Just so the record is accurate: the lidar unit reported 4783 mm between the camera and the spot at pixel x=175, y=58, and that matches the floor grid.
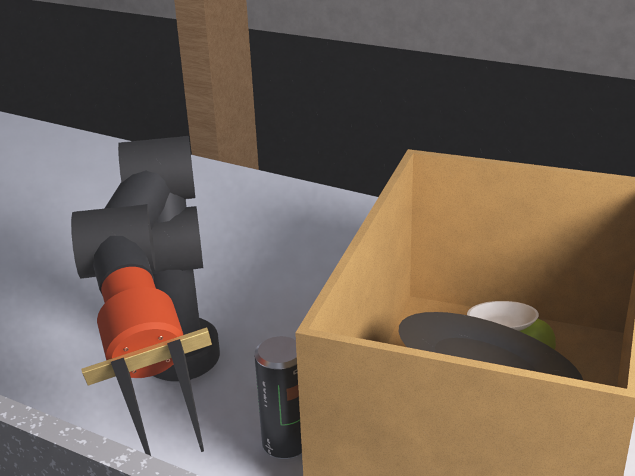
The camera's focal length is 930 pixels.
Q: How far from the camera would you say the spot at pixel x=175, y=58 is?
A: 4783 mm
